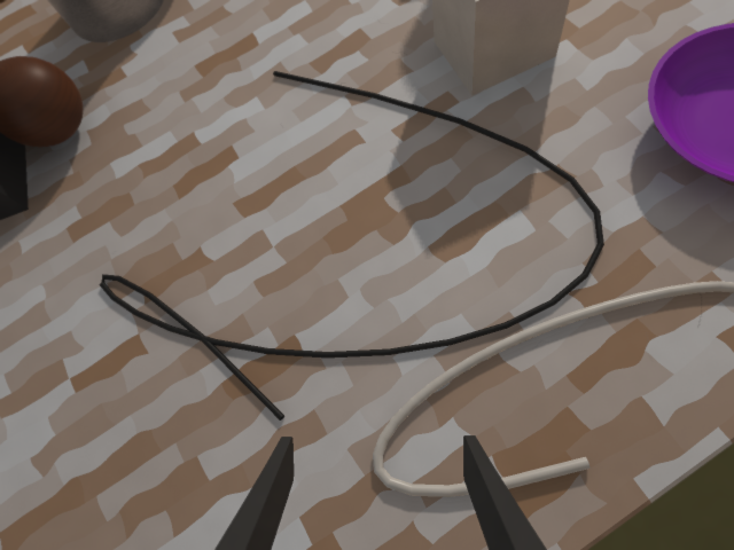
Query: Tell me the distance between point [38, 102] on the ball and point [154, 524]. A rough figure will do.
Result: 26 cm
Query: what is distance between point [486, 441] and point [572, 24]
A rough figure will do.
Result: 26 cm
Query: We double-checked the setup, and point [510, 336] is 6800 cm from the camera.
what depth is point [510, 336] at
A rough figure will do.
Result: 6800 cm can't be right. It looks like about 25 cm.
